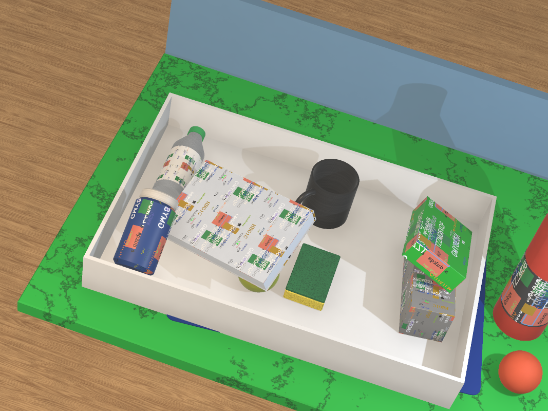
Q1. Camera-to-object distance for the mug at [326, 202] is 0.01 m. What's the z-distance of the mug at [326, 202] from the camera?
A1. I think there's been a mix-up: it looks like 1.75 m, not 0.01 m.

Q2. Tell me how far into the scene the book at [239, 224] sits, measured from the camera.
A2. 1.65 m

